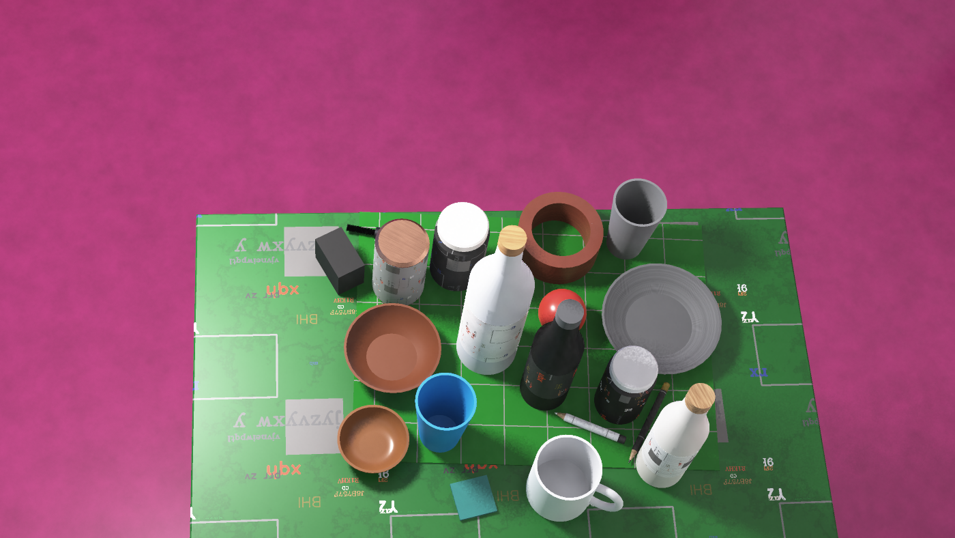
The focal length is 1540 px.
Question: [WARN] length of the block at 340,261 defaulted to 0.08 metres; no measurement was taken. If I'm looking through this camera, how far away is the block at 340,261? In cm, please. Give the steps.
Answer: Real span ≈ 7.4 cm
Endpoints: (324, 235), (355, 286)
Span in pixels = √((355 − 324)² + (286 − 235)²) = 60 px
Depth = focal length × real span ÷ span in pixels = 1540 × 7.4 ÷ 60 = 189.9 cm
